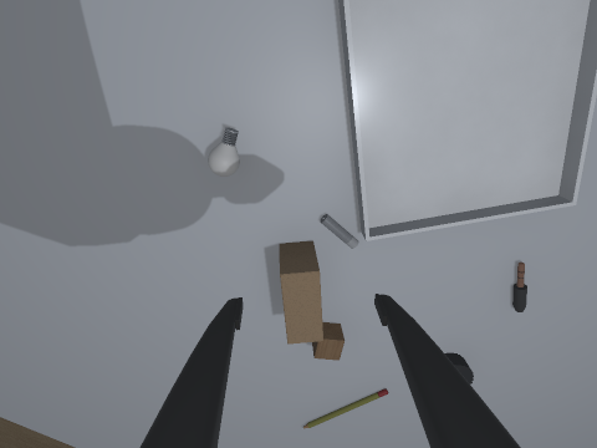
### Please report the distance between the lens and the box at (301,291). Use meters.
0.312

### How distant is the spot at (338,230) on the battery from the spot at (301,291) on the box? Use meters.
0.071

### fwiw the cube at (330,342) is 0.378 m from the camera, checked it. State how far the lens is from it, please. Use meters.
0.378

